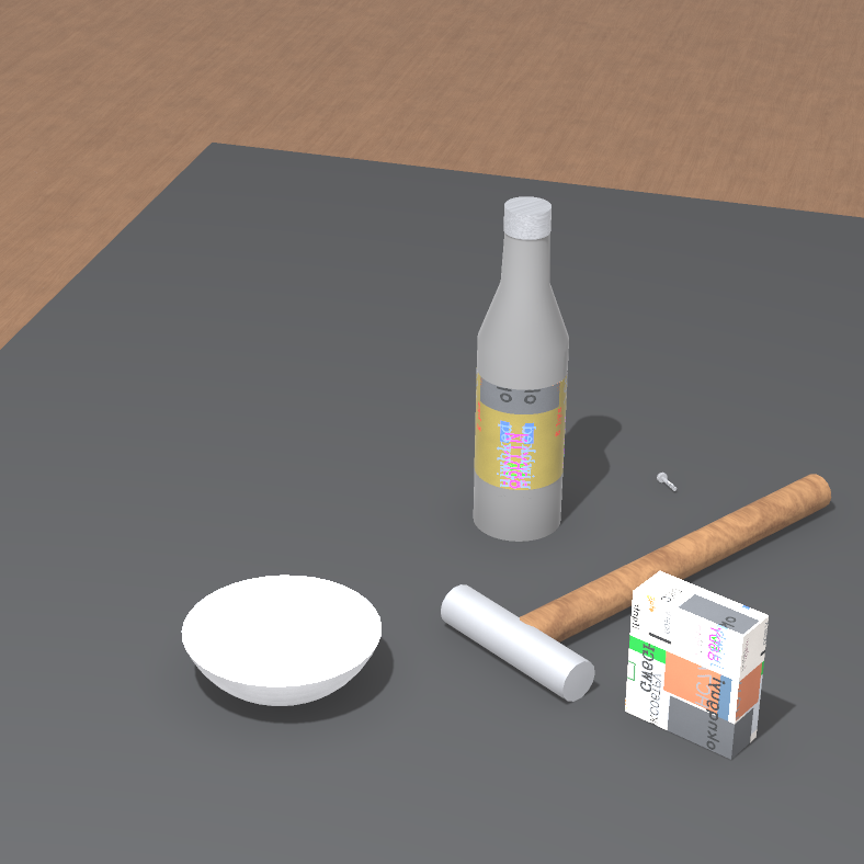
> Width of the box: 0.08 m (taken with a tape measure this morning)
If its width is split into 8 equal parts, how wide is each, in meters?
0.01 m
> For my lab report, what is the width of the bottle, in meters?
around 0.06 m
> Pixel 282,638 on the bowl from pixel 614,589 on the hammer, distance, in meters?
around 0.21 m
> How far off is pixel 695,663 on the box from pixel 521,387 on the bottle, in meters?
around 0.25 m
